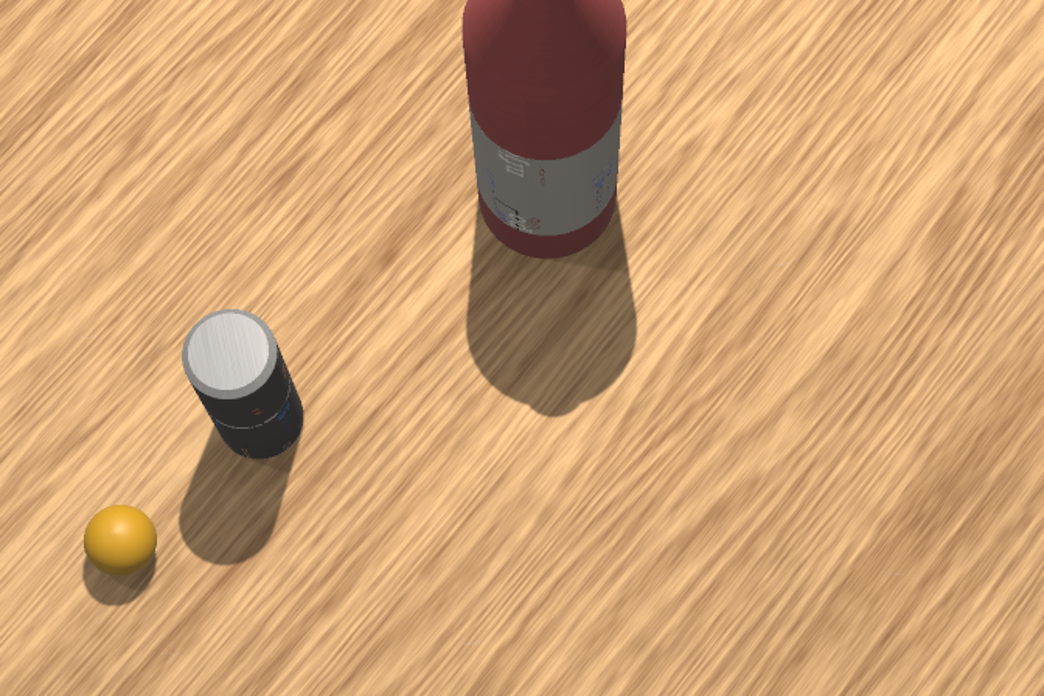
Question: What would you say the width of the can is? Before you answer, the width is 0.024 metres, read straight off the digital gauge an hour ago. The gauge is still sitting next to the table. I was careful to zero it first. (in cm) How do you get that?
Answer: Physical size ≈ 2.4 cm, as given
Answer: 2.4 cm
